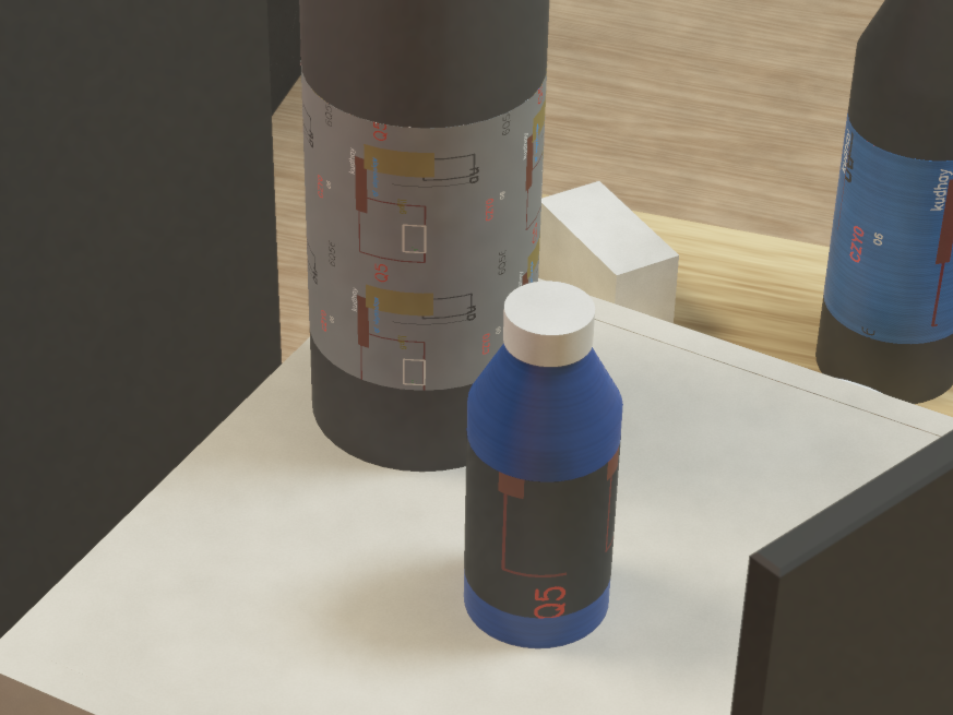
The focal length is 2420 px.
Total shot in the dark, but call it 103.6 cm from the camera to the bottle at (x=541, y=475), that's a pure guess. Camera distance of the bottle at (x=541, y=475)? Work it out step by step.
Real size ≈ 5.2 cm
Edges: (466, 462), (618, 467)
Apparent size = √((618 − 466)² + (467 − 462)²) = 152 px
Depth = focal length × real size / apparent size = 2420 × 5.2 / 152 = 82.8 cm
